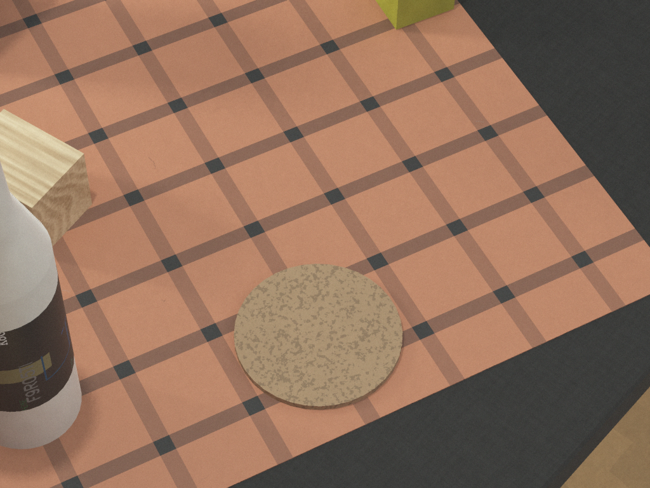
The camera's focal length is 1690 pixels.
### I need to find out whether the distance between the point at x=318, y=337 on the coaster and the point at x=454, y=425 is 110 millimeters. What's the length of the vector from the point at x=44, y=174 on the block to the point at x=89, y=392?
Around 127 millimeters

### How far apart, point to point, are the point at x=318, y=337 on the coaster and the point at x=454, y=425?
Around 92 millimeters

